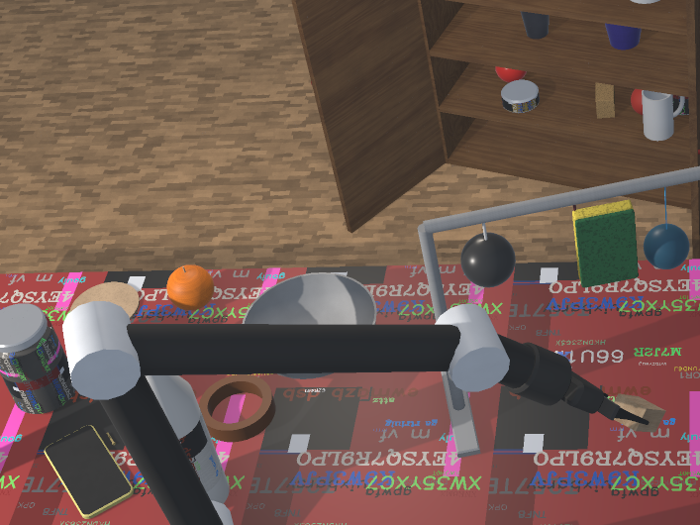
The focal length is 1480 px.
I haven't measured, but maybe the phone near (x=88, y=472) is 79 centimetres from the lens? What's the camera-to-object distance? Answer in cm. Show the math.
Physical size ≈ 7.2 cm
Endpoints: (64, 486), (112, 457)
Apparent size = √((112 - 64)² + (486 - 457)²) = 56 px
Distance from the camera = focal length · physical size / apparent size = 1480 · 7.2 / 56 = 190.3 cm
